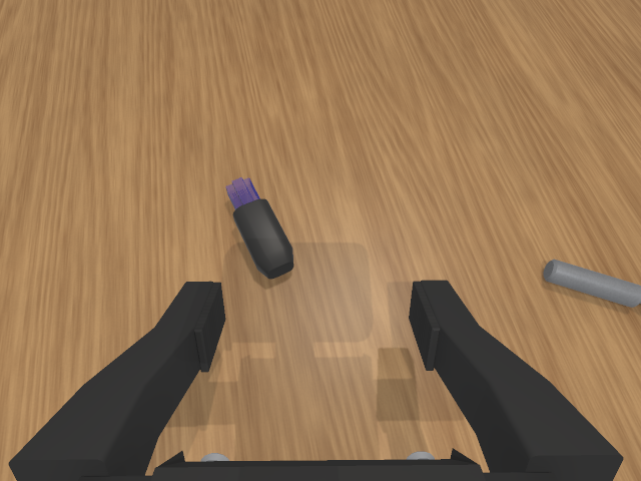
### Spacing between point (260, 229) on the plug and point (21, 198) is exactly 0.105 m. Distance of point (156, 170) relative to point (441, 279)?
0.131 m

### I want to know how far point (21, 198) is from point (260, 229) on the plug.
0.105 m

